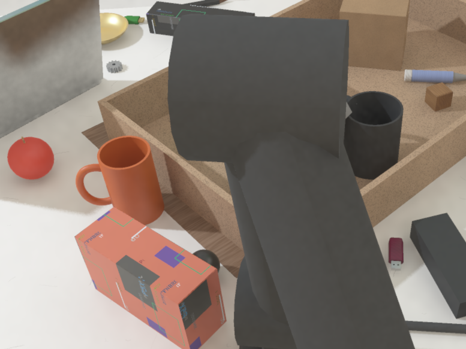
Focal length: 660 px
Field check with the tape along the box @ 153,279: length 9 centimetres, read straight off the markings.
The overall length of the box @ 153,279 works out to 9 centimetres.
